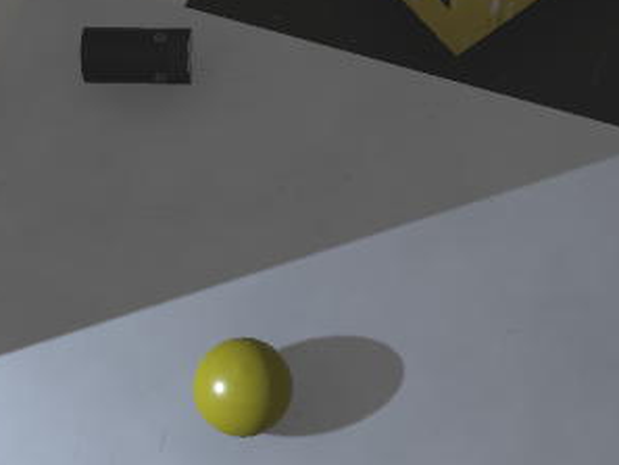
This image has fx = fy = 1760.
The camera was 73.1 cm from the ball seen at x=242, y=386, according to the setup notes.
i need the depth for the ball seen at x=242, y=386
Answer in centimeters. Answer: 73.1 cm
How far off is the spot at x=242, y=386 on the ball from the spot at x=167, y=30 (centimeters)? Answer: about 18.7 cm
